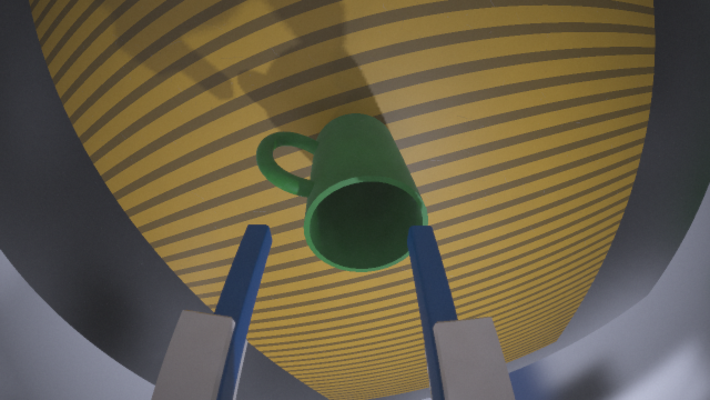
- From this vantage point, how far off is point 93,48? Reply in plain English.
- Estimated at 0.14 meters.
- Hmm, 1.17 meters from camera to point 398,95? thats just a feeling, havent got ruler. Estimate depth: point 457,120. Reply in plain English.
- 0.21 meters, roughly.
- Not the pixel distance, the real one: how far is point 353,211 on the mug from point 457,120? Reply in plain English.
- That's roughly 0.11 meters.
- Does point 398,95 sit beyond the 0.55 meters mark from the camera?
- No
